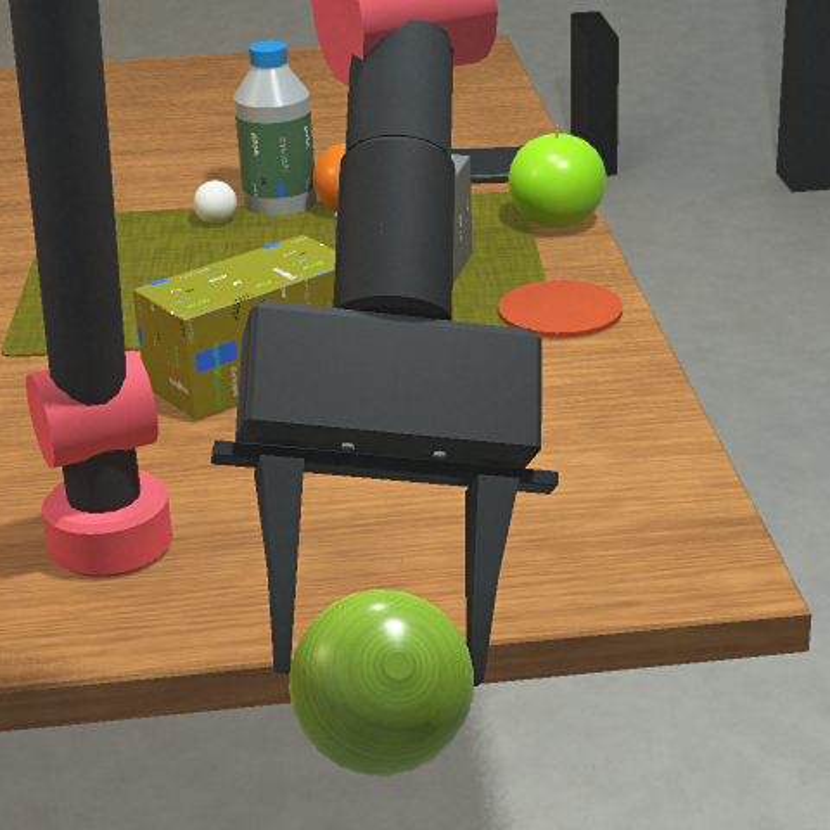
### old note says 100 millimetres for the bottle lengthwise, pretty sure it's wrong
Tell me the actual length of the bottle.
approximately 139 millimetres

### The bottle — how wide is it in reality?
approximately 59 millimetres

